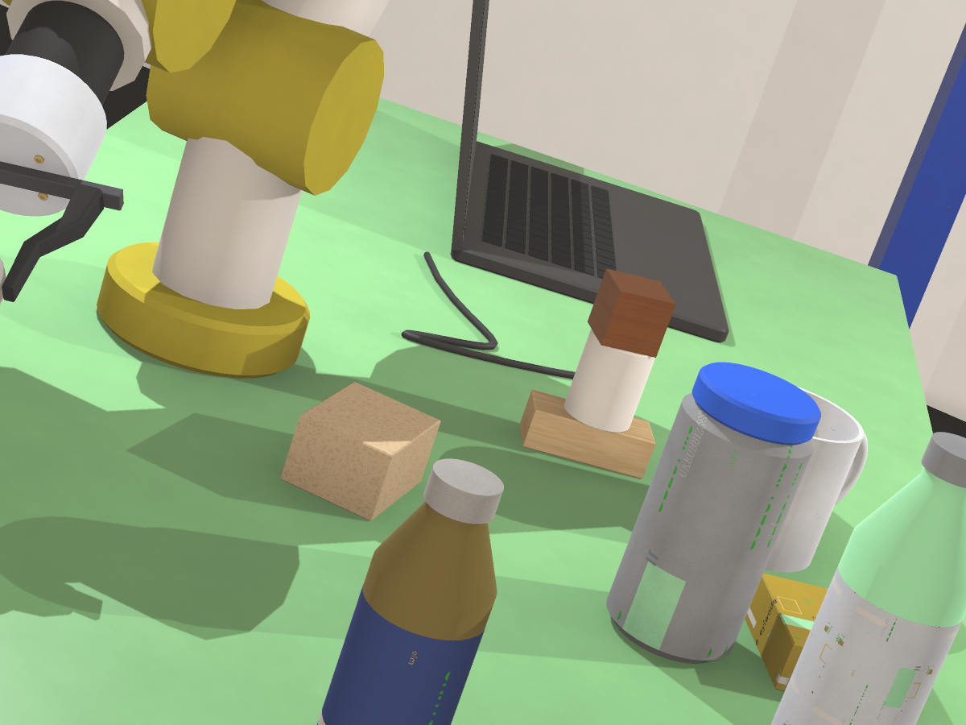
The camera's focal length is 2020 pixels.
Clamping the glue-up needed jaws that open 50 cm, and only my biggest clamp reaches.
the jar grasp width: 7 cm.
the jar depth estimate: 102 cm.
